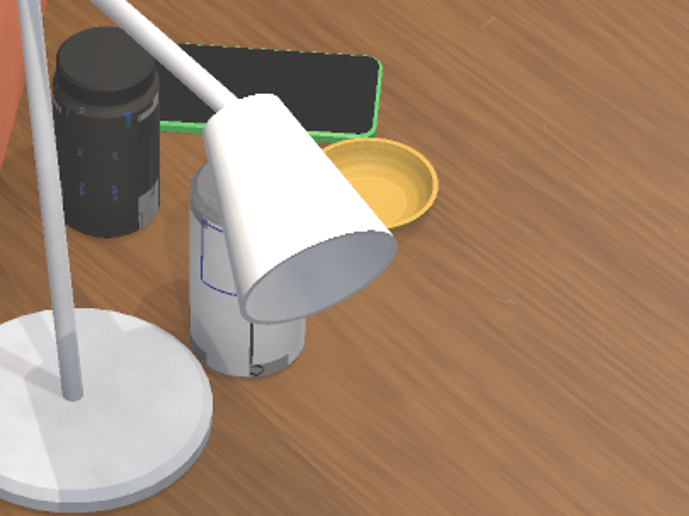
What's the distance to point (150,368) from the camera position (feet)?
Around 8.2 feet.
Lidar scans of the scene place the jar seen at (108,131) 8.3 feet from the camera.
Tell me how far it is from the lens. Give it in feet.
8.3 feet.
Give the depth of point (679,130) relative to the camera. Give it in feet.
That's 8.8 feet.
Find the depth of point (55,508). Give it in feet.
The depth is 8 feet.
